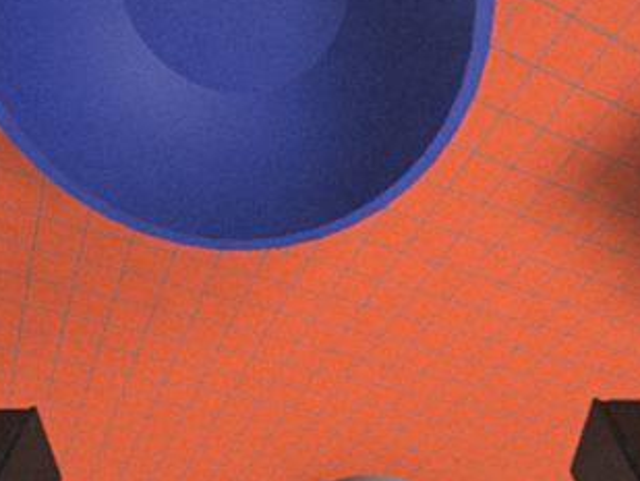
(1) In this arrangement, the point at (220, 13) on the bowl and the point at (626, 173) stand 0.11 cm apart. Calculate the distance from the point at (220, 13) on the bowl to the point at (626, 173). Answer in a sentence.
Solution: 0.11 cm can't be right. It looks like about 0.107m.
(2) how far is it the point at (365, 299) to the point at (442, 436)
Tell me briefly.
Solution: Somewhere around 0.089m.
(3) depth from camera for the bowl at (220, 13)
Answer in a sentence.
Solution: The depth is 0.128m.
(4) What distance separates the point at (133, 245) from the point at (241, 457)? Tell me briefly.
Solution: Looks like 0.116m.
